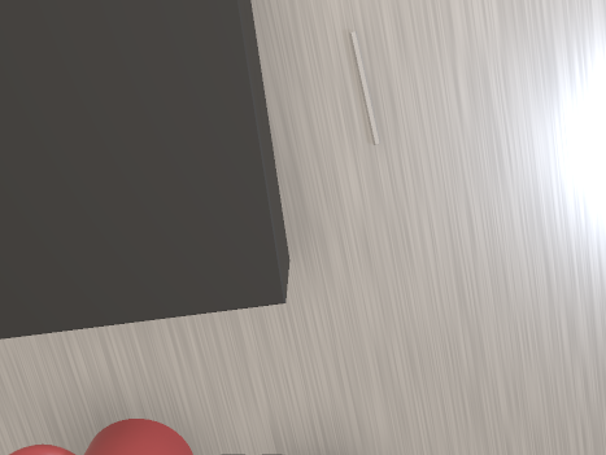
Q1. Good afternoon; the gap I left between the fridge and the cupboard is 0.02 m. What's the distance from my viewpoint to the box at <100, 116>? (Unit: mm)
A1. 271

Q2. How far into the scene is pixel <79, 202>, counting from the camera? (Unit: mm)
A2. 281

